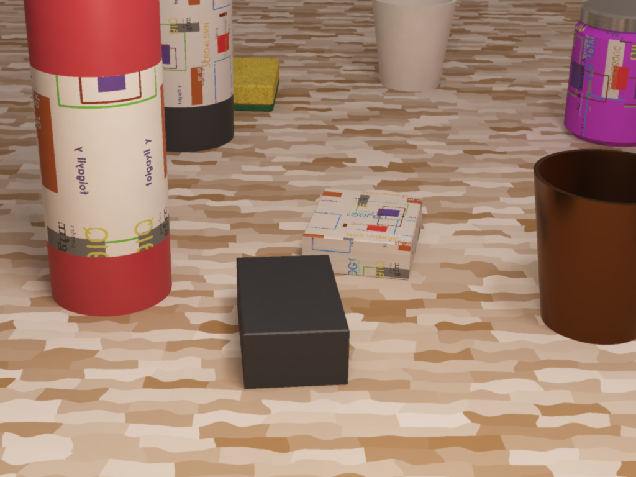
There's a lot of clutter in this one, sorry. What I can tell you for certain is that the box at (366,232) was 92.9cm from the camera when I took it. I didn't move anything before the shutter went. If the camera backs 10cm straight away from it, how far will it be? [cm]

102.9cm

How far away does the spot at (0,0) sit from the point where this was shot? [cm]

About 189.7cm

